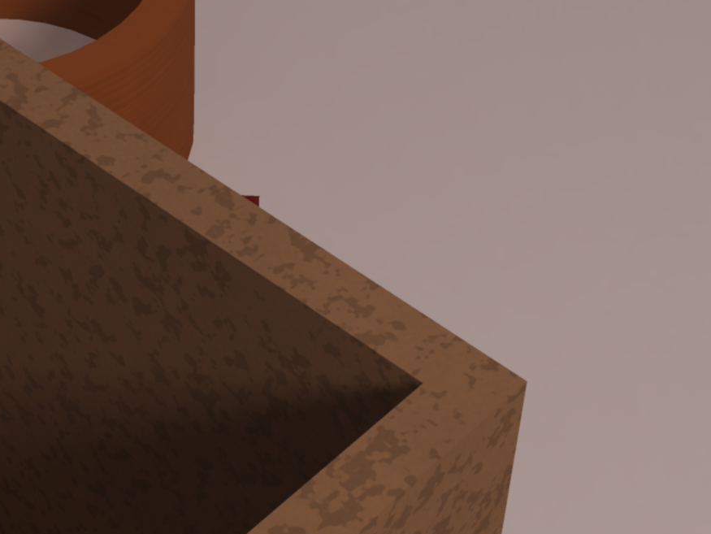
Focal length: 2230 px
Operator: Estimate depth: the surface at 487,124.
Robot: 50.8 centimetres
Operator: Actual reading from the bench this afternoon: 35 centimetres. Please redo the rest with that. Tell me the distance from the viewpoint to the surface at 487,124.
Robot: 35 centimetres
